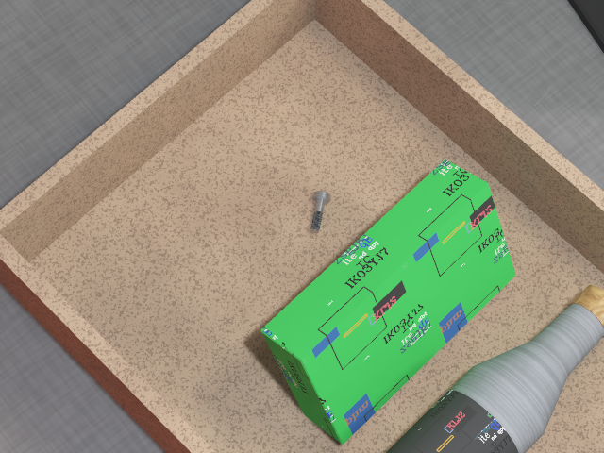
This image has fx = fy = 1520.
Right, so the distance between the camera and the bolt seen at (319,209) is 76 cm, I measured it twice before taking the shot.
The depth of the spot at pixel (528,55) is 81 cm.
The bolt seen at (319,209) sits 76 cm from the camera.
